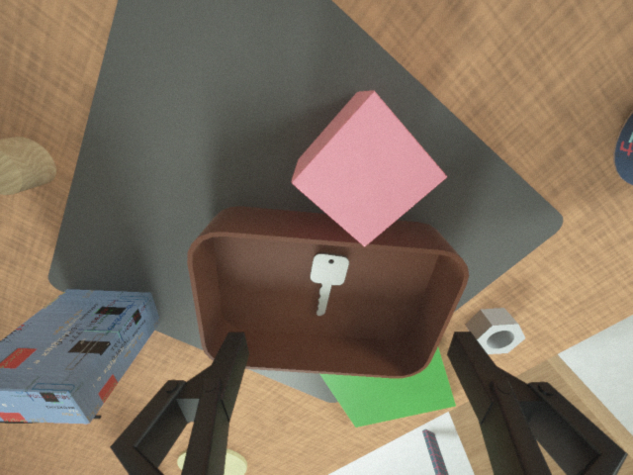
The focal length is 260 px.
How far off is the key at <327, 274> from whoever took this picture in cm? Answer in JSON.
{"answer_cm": 18.4}

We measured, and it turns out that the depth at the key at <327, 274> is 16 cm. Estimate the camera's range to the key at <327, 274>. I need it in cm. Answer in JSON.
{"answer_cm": 16}

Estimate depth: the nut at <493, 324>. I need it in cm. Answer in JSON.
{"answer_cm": 16.8}

